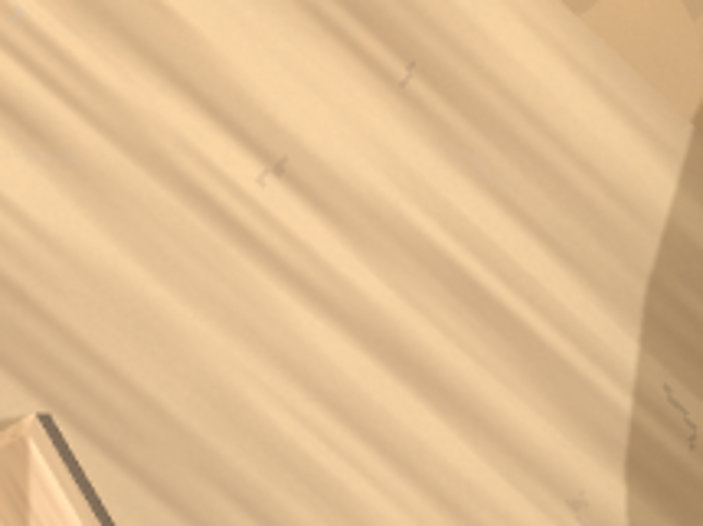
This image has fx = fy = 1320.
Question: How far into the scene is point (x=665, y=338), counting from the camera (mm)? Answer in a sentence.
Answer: That's 173 mm.

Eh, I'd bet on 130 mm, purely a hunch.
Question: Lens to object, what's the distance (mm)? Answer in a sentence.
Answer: Point (x=665, y=338) sits about 173 mm away.

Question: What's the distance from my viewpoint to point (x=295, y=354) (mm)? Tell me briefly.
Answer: Maybe 163 mm.

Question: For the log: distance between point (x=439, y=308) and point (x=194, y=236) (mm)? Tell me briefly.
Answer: Roughly 32 mm in a straight line.

